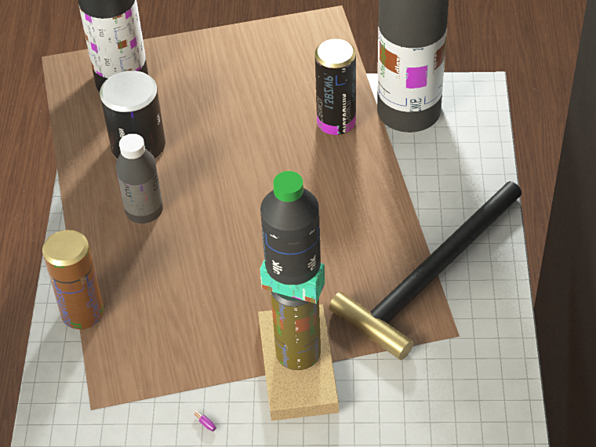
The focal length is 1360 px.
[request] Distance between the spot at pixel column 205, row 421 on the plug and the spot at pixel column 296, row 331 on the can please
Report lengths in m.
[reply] 0.15 m
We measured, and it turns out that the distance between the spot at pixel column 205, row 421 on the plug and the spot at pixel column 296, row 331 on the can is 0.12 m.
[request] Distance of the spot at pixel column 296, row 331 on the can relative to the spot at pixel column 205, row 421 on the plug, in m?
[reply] 0.12 m
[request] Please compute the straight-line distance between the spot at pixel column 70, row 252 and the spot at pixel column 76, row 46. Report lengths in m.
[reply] 1.21 m
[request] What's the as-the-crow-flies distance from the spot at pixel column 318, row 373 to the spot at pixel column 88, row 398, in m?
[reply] 0.21 m
